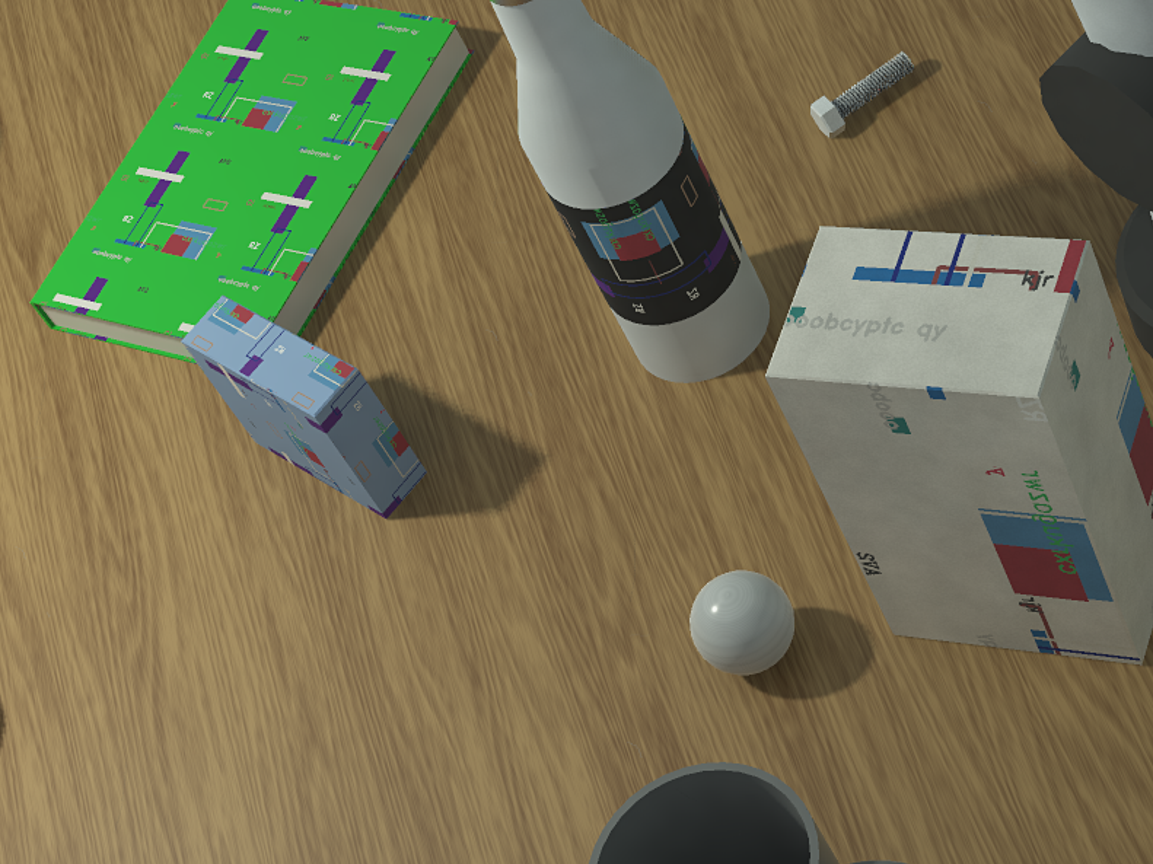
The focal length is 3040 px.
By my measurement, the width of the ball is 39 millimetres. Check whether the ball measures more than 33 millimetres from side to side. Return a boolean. True
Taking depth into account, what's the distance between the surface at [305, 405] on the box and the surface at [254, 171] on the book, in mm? 210
